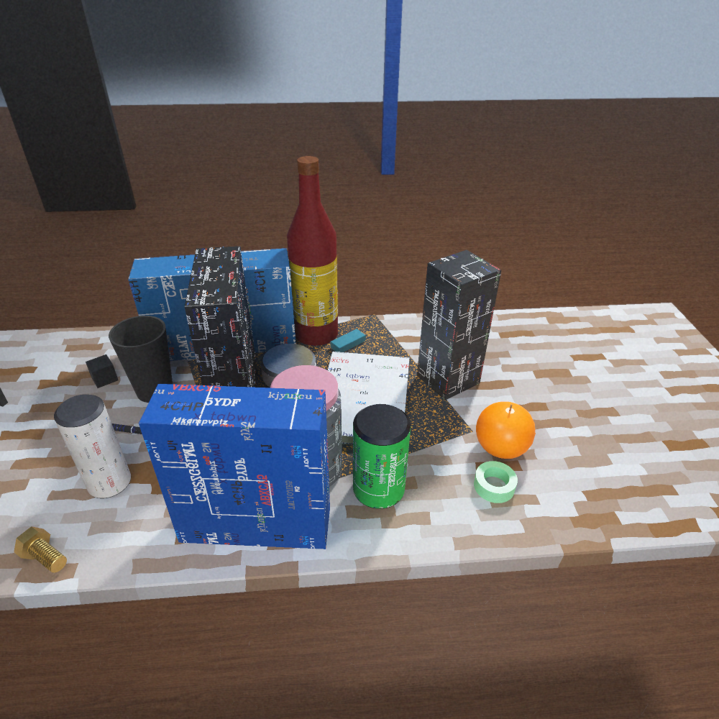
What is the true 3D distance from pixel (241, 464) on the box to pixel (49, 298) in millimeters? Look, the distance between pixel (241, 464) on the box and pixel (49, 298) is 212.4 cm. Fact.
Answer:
2124mm
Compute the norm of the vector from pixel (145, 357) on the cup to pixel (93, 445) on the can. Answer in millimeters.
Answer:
168mm
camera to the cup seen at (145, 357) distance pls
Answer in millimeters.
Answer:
774mm.
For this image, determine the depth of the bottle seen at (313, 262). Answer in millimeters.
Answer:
847mm from the camera.
